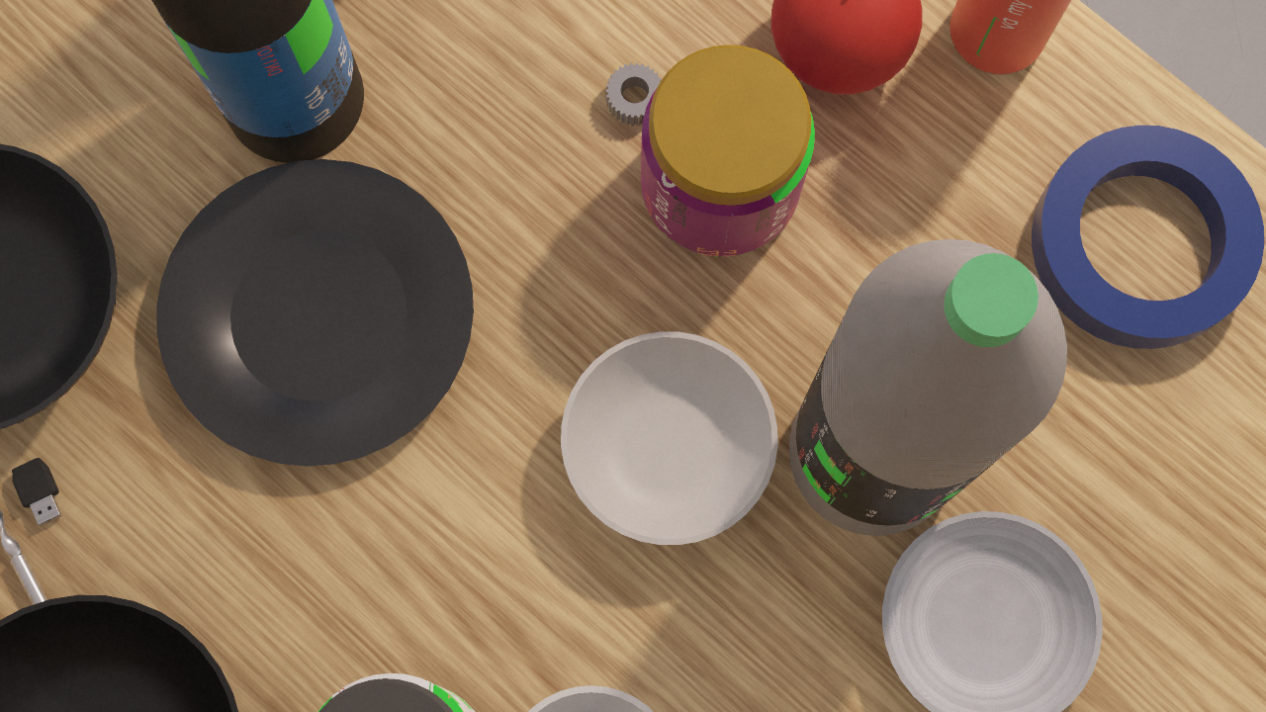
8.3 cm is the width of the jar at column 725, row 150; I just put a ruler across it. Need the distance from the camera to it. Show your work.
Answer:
Real size ≈ 8.3 cm (given)
Opposite edges: (642, 130), (806, 171)
Size in the image = √((806 − 642)² + (171 − 130)²) = 169 px
Focal length ≈ 1770 px
Distance from the camera = focal length × real size / size in the image = 1770 × 8.3 / 169 = 86.9 cm
